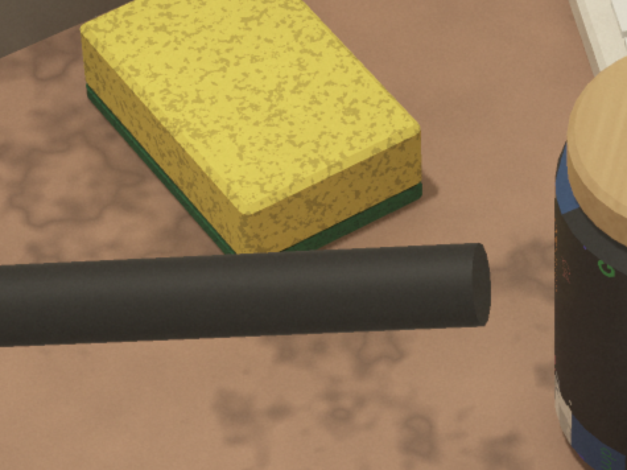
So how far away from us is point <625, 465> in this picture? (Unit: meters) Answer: approx. 1.28m
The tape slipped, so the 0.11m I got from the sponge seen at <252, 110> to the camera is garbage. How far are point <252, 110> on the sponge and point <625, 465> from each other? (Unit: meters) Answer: approx. 0.17m
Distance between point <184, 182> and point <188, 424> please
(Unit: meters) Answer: approx. 0.09m
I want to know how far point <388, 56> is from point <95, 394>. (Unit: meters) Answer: approx. 0.16m
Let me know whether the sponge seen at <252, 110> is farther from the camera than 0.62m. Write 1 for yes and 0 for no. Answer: 1
